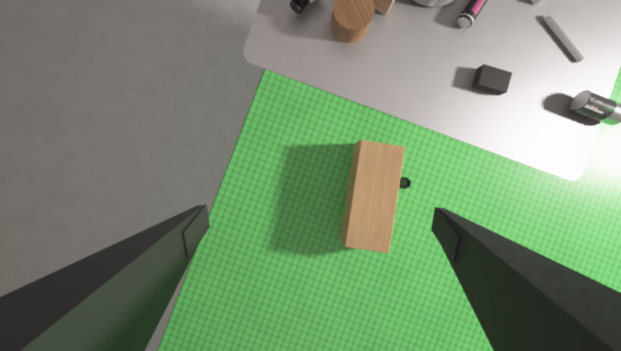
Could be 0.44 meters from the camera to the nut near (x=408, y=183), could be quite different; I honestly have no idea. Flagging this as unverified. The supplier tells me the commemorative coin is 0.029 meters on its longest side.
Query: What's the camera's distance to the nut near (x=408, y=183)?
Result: 0.359 meters or so.
